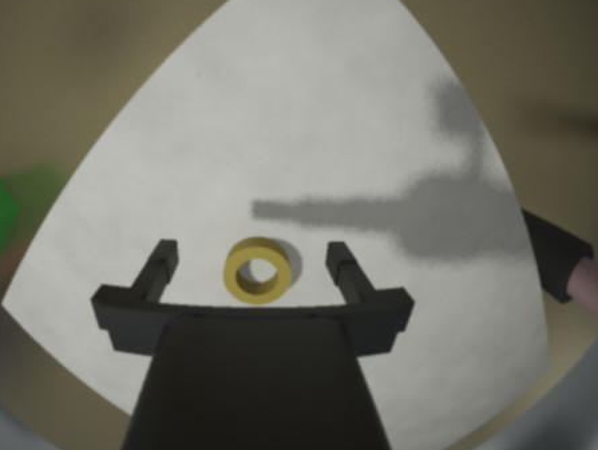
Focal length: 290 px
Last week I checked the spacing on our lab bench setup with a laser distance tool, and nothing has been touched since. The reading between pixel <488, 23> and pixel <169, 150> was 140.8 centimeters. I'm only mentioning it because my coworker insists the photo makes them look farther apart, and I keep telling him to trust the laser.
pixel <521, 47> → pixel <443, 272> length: 142.5 centimeters
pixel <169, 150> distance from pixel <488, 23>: 140.8 centimeters
